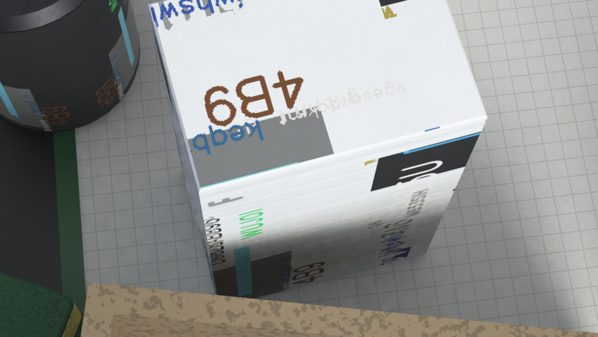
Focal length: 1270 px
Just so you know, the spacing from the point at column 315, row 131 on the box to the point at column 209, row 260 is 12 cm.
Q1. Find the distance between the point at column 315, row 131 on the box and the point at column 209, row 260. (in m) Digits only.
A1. 0.12

